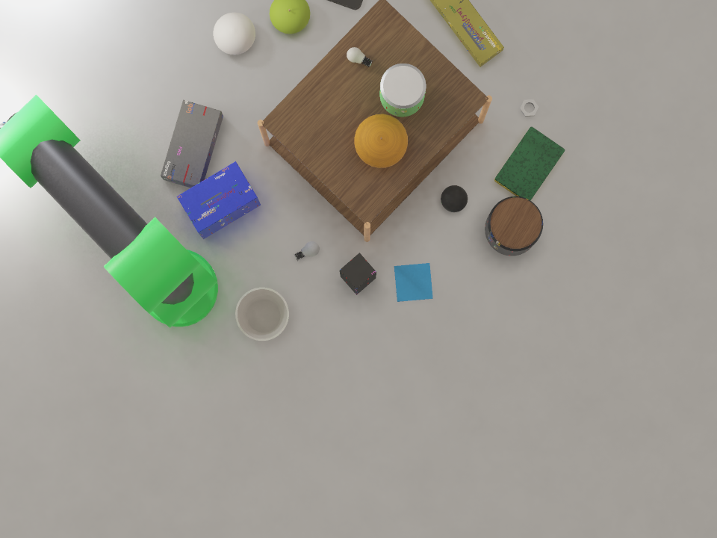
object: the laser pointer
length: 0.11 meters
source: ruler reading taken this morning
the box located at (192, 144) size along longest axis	0.13 meters
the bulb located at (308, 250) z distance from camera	4.84 meters
